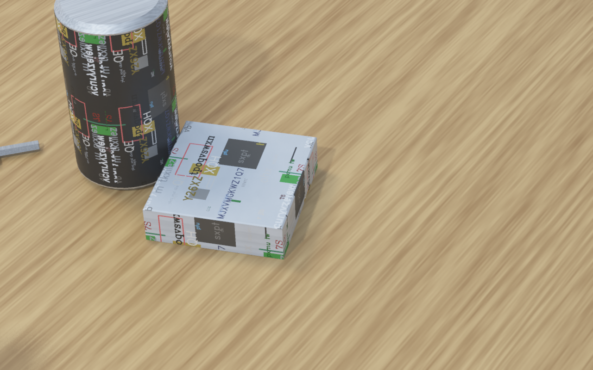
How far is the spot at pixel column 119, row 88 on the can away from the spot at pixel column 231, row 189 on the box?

About 3.5 inches.

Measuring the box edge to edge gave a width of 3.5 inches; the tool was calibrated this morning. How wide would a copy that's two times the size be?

That comes to 7 inches.

